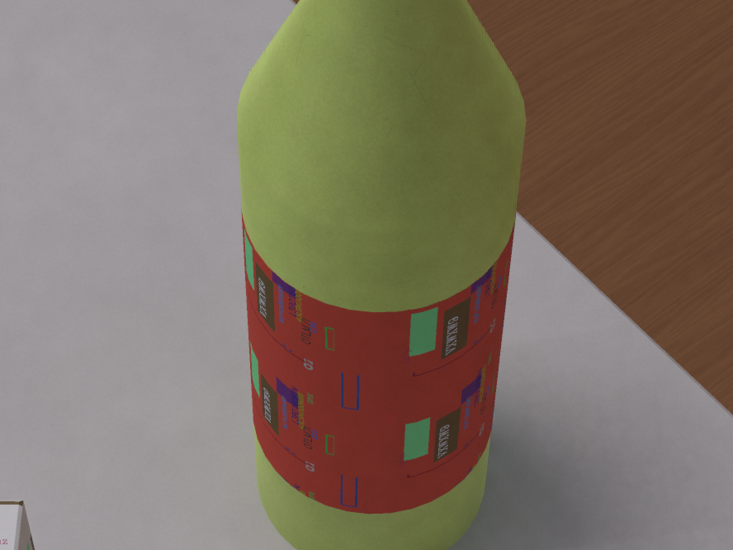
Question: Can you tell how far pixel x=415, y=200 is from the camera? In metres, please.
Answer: 0.551

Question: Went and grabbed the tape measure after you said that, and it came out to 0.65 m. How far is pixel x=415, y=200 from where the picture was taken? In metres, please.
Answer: 0.65

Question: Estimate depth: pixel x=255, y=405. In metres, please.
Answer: 0.794

